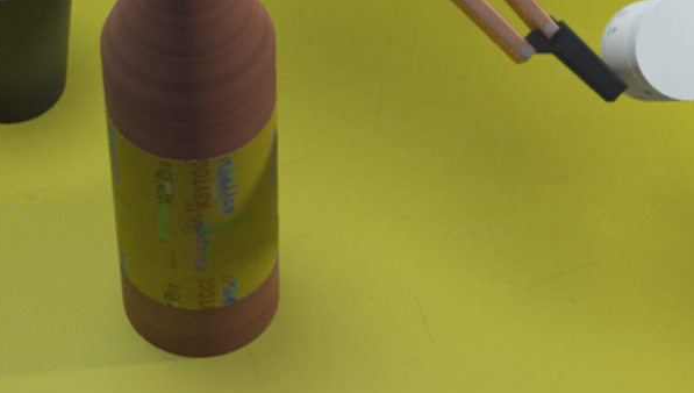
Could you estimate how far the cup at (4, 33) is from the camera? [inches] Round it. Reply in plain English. In camera coordinates, the cup at (4, 33) has a depth of 53 inches.
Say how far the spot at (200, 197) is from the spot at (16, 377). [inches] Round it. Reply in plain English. The straight-line distance between the spot at (200, 197) and the spot at (16, 377) is 6 inches.
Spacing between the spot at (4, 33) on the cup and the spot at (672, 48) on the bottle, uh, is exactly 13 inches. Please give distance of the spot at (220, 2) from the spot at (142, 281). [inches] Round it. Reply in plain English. Measured point to point, the spot at (220, 2) and the spot at (142, 281) are 7 inches apart.
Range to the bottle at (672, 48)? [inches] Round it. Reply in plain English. The distance from the camera to the bottle at (672, 48) is 47 inches.
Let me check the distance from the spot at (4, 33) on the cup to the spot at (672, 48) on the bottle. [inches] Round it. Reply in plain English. The vector from the spot at (4, 33) on the cup to the spot at (672, 48) on the bottle has a length of 13 inches.
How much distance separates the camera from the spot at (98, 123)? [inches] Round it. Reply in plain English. The spot at (98, 123) sits 55 inches from the camera.
